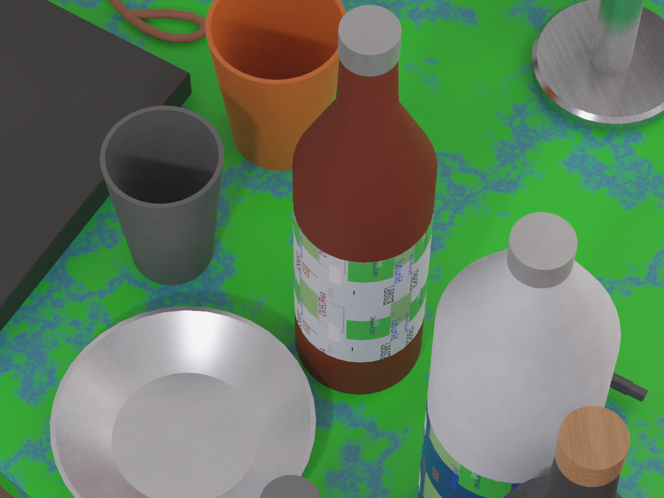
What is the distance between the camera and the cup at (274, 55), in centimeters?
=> about 130.1 centimetres
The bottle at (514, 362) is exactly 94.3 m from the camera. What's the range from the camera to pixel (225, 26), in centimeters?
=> about 125.5 centimetres
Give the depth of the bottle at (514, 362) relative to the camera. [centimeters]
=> About 94.3 centimetres, going by the photo. Is 94.3 m a typo?
